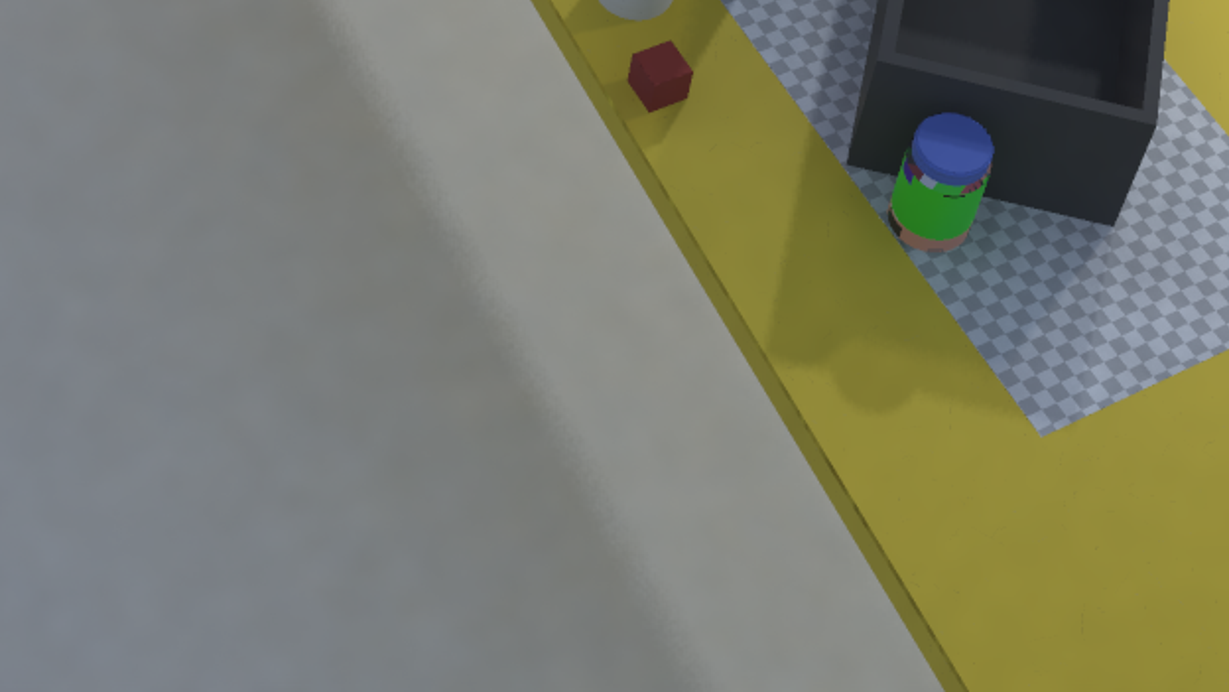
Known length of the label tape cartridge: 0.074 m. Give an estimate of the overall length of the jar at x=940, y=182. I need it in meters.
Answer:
0.1
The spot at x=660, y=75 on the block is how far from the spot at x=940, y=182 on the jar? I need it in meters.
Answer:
0.23
